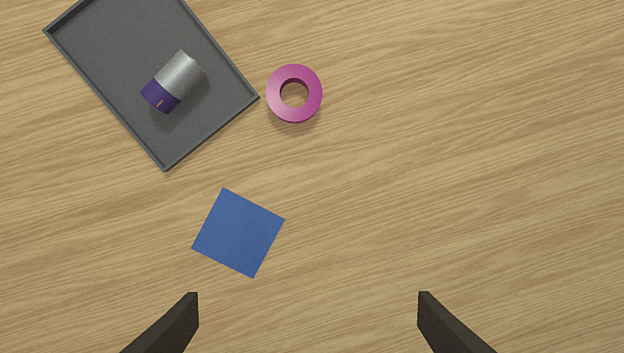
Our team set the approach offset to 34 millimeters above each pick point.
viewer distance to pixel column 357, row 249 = 325 millimeters
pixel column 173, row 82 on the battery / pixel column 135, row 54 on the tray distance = 73 millimeters
